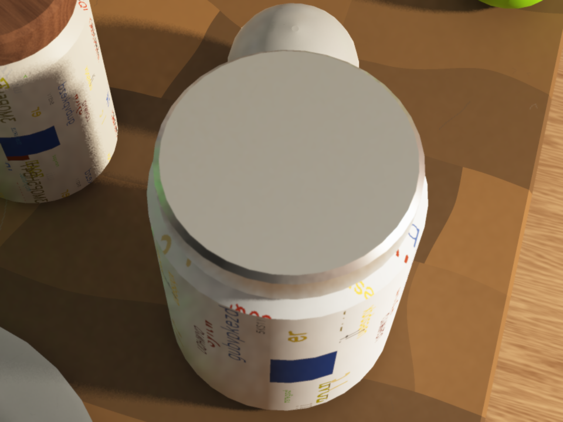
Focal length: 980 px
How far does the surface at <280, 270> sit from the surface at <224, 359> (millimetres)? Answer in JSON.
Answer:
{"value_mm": 73}
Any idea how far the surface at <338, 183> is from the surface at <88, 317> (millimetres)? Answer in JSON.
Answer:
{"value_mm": 152}
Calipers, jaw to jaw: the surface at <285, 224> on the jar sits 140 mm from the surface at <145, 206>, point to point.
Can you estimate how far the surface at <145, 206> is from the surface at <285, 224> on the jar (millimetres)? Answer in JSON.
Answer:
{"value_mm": 140}
